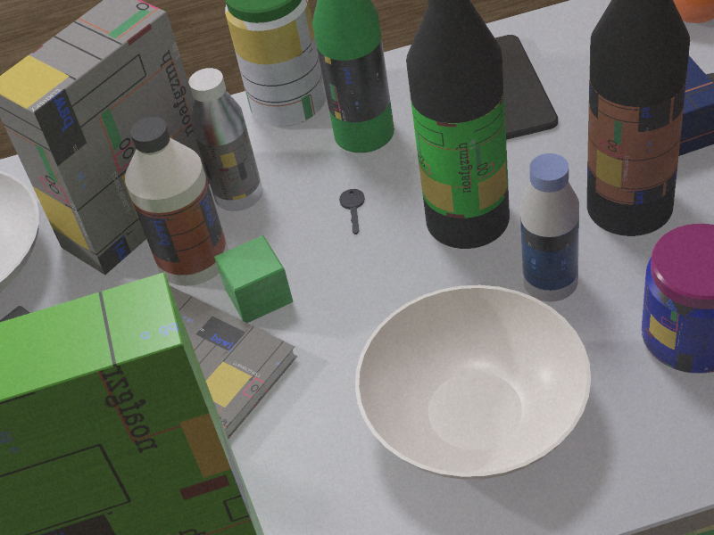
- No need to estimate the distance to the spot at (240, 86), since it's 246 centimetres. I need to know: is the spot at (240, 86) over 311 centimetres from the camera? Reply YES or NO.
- NO
